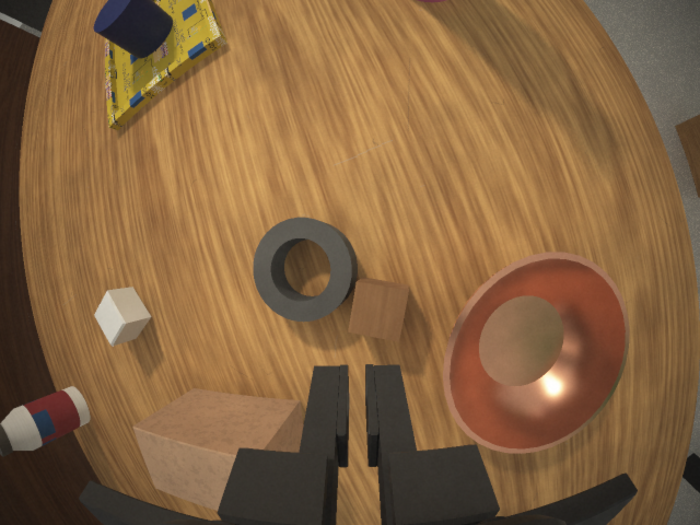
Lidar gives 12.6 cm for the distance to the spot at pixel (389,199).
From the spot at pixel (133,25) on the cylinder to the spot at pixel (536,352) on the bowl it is 27.1 cm.
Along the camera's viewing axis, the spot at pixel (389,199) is 12.6 cm out.
